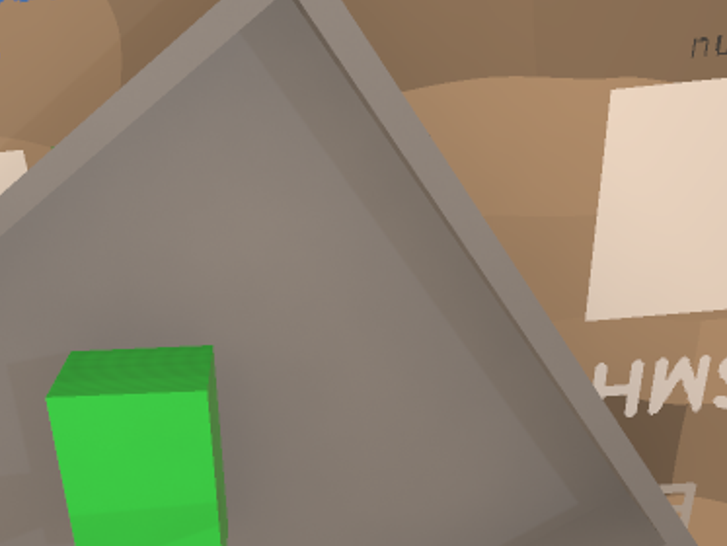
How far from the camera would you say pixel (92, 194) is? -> 0.172 metres.
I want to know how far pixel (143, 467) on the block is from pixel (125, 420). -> 0.014 metres.
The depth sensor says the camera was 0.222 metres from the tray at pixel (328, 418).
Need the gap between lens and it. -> 0.222 metres.
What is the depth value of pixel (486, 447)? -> 0.233 metres.
